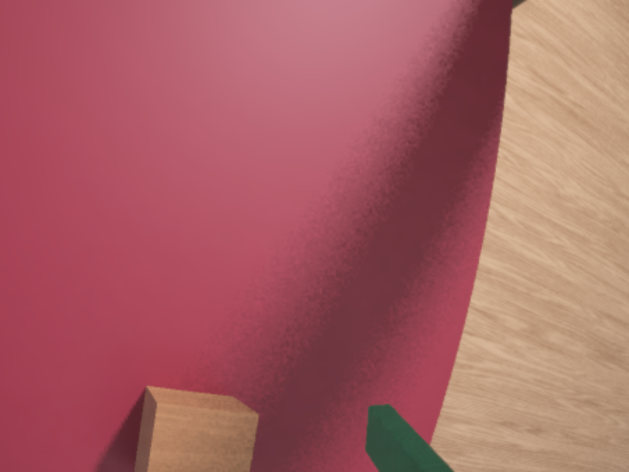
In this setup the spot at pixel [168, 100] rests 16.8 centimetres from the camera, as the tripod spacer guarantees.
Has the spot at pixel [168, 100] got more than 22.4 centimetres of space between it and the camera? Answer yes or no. no
